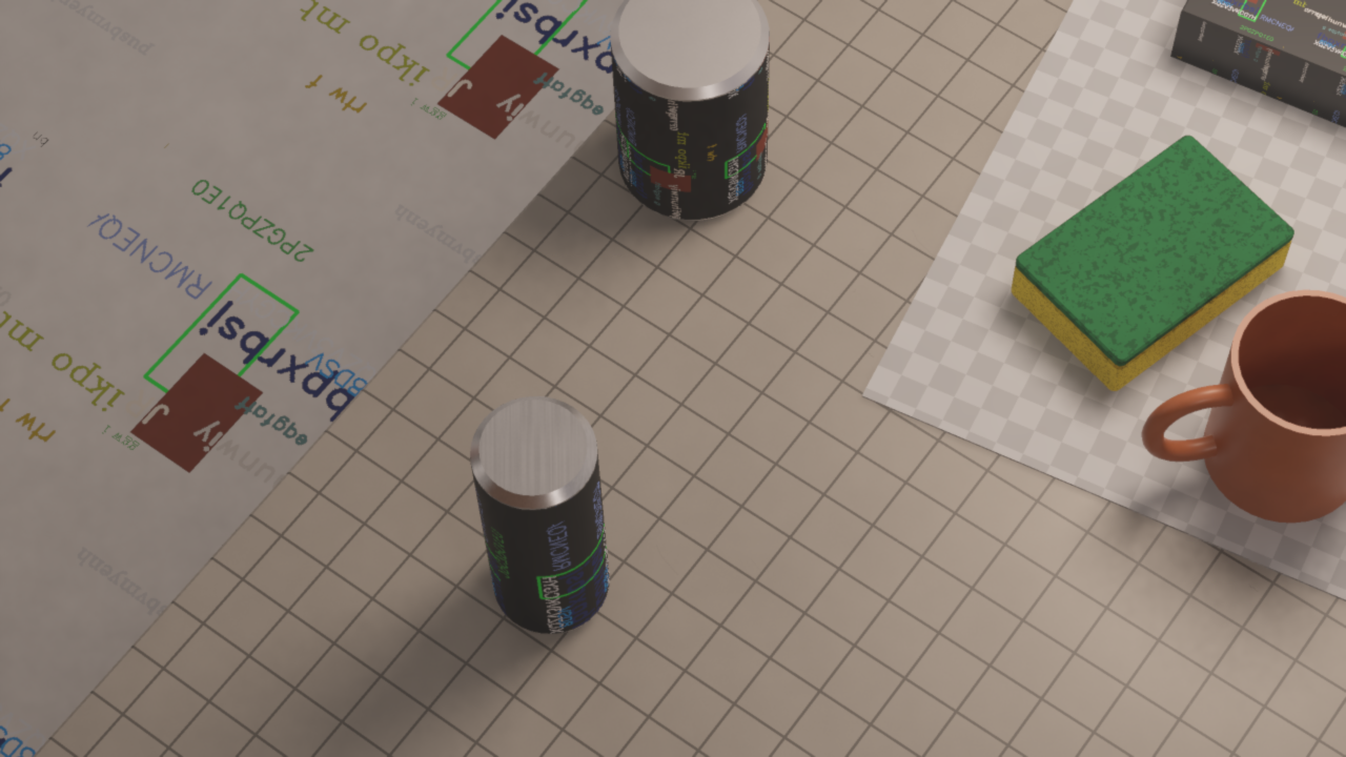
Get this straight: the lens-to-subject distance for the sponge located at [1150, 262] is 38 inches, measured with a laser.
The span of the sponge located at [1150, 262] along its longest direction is 3.5 inches.
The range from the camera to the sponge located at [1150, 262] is 38 inches.
